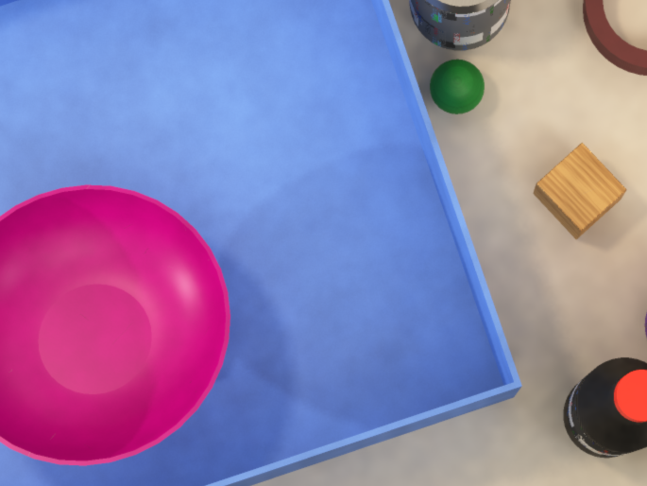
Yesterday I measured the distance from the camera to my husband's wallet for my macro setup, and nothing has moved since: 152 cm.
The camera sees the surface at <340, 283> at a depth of 134 cm.
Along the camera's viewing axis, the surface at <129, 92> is 137 cm out.
